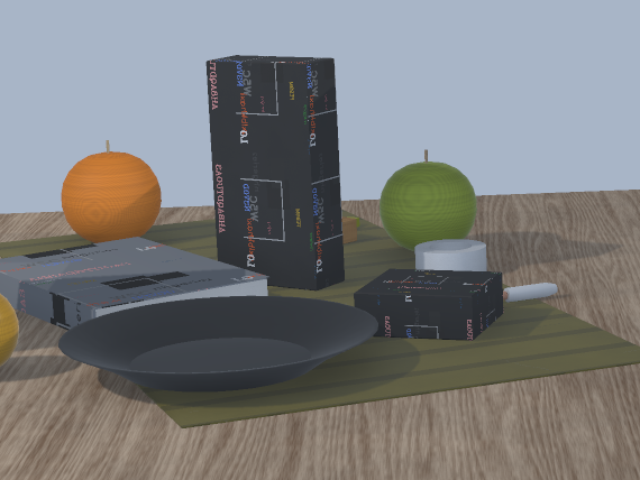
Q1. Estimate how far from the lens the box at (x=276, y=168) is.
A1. roughly 5 feet

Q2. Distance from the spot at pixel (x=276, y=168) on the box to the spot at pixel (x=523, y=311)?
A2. roughly 0.7 feet

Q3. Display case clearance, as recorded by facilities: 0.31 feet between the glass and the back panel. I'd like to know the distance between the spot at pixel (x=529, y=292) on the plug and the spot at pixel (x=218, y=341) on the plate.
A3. roughly 0.8 feet

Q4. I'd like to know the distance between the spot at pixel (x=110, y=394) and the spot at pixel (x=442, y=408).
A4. roughly 0.7 feet

